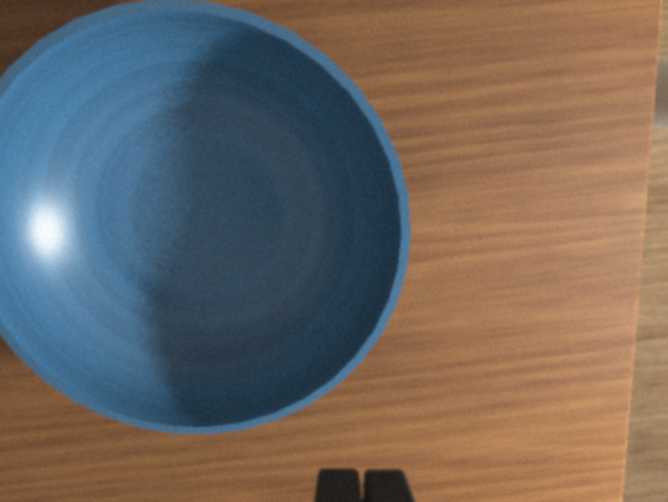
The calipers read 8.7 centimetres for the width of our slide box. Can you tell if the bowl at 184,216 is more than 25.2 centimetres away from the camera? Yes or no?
No

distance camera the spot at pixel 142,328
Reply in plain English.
That's 20.2 centimetres.

